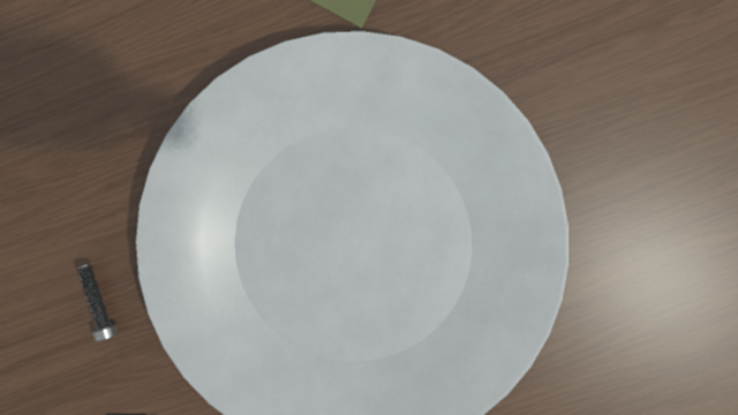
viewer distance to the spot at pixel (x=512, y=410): 0.44 m
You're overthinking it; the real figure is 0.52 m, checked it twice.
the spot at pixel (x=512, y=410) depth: 0.52 m
